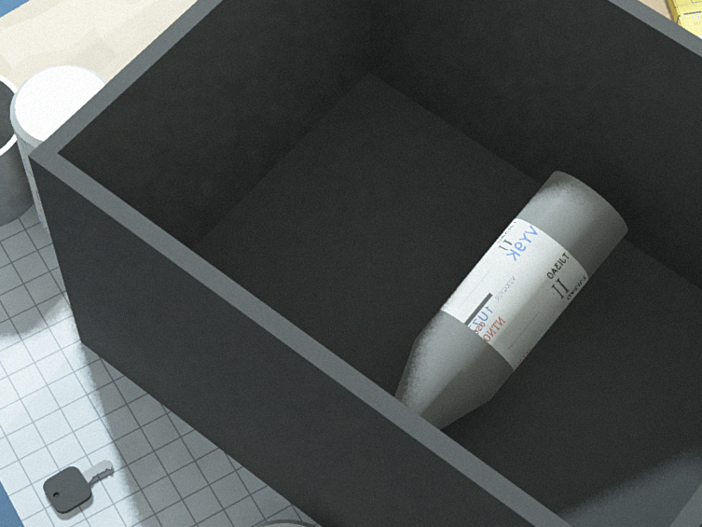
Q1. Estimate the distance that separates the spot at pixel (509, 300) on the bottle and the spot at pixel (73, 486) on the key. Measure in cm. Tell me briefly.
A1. approx 29.4cm

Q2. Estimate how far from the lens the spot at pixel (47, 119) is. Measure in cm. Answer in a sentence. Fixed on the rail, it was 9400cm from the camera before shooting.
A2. It looks closer to 103.8cm, so I'd double-check that 9400cm.

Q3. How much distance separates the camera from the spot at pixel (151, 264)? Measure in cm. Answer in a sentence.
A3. The spot at pixel (151, 264) sits about 90cm away.

